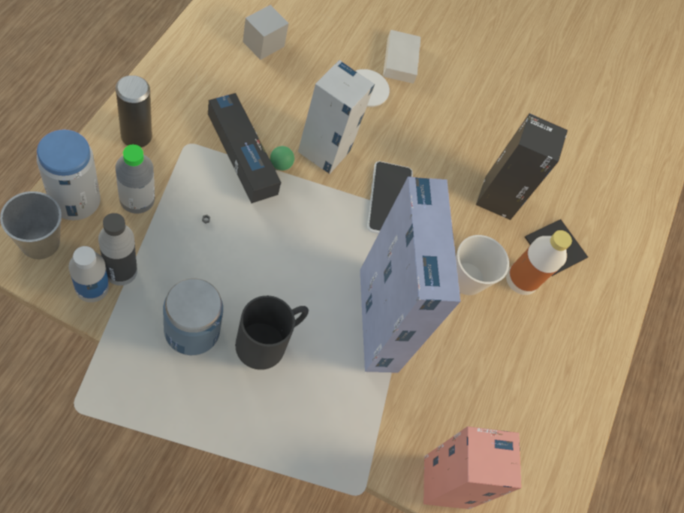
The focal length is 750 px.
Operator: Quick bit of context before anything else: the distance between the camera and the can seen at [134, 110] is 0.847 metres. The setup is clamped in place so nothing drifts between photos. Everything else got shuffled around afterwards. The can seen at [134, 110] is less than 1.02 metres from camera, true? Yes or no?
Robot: Yes.
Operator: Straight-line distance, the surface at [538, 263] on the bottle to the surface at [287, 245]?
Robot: 0.294 metres.
